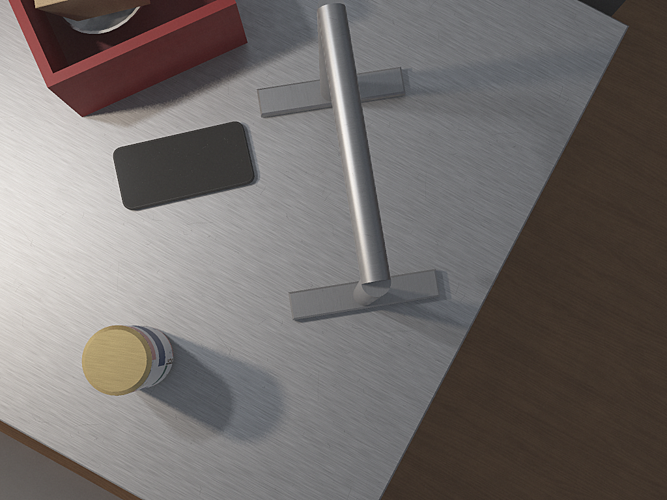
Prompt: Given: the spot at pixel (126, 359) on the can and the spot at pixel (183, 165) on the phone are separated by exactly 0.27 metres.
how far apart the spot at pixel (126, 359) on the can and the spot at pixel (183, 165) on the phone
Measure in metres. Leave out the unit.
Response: 0.27

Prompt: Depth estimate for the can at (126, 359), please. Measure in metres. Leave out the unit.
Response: 0.948

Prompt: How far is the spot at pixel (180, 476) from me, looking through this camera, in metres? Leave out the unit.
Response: 1.074

